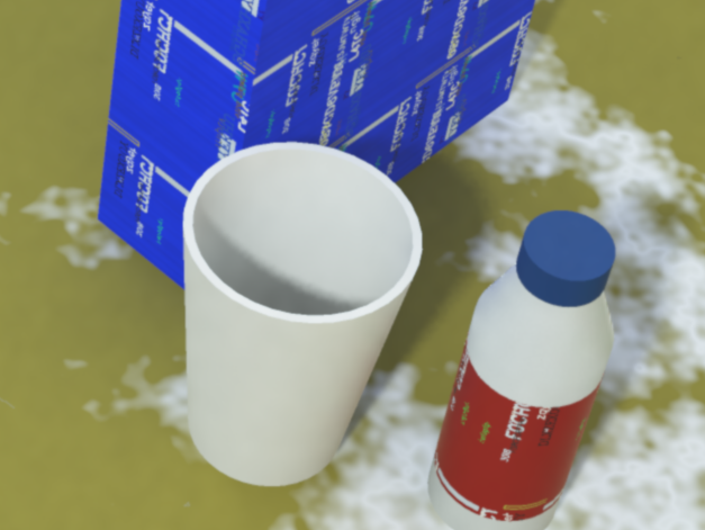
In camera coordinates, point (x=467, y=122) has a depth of 1043 mm.
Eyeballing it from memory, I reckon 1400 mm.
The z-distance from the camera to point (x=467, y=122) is 1043 mm.
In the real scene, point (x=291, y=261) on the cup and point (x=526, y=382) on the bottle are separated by 111 mm, point to point.
